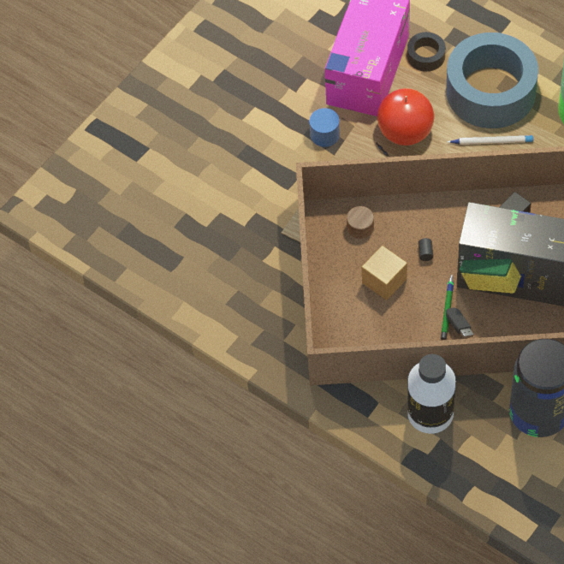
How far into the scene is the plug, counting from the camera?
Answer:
Roughly 2.27 m from the viewpoint.
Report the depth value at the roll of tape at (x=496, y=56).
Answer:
Estimated at 2.47 m.
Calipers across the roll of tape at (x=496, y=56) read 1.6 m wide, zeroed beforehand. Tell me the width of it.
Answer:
Roughly 0.11 m. The 1.6 m figure must have the wrong number or unit.
